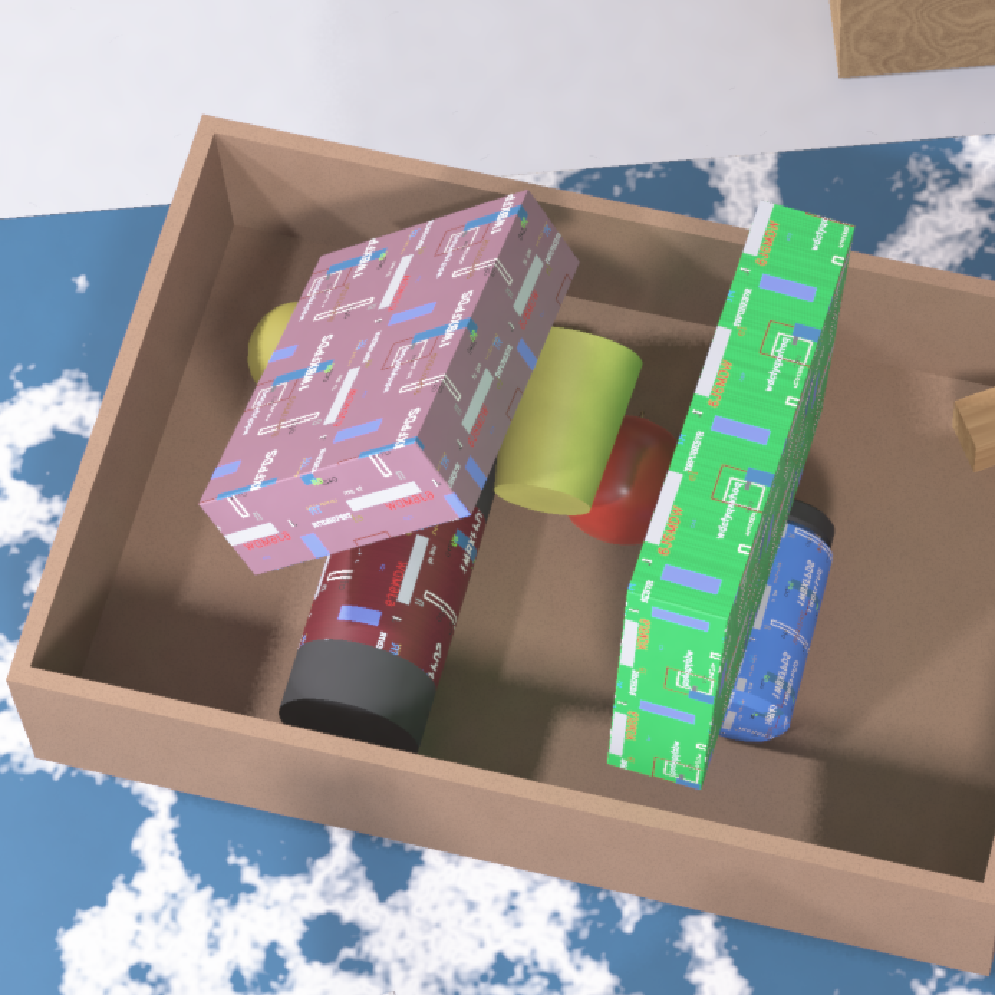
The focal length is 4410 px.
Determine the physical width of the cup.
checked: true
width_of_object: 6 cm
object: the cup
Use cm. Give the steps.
True size = 6.0 cm (your figure)
So the width is 6.0 cm.
